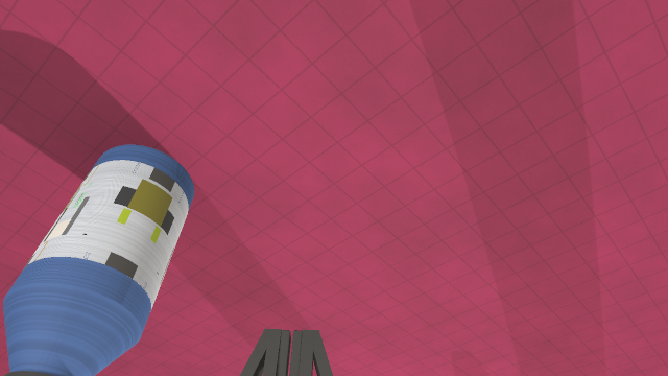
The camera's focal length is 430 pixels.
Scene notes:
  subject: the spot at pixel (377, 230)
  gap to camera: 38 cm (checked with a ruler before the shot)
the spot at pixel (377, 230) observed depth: 38 cm.
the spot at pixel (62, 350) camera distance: 22 cm.
